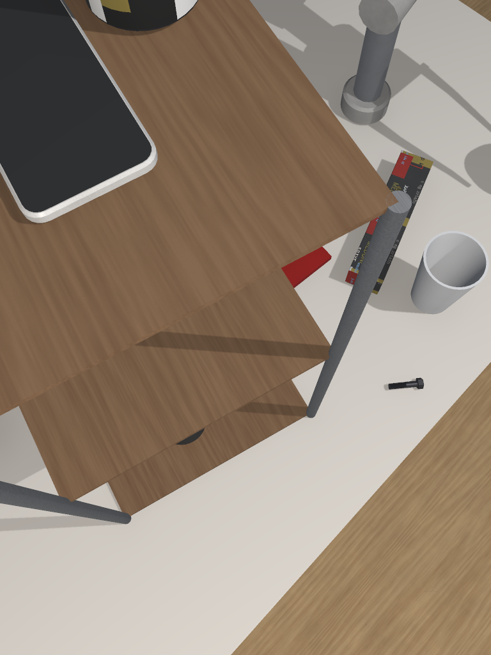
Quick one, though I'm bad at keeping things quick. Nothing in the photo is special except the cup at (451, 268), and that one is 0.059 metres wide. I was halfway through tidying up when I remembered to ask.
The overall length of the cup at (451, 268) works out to 0.093 metres.
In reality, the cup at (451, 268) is 0.059 metres wide.
